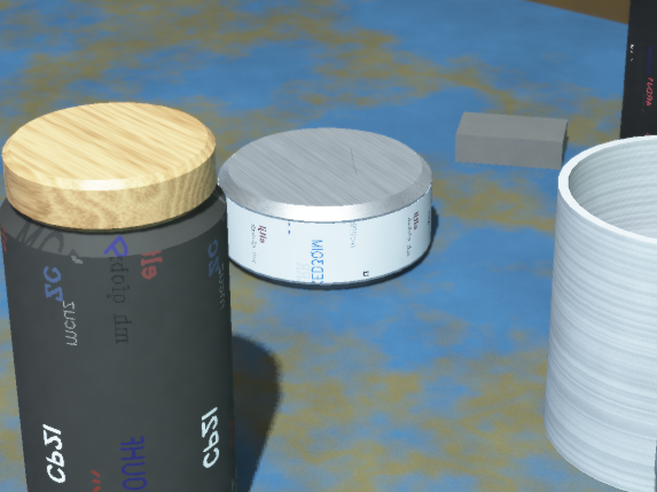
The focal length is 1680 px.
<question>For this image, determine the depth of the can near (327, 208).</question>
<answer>629 mm</answer>
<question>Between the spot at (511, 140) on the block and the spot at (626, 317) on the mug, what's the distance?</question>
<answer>253 mm</answer>
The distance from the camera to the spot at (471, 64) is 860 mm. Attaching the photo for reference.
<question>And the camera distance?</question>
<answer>860 mm</answer>
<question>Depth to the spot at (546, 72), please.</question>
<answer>849 mm</answer>
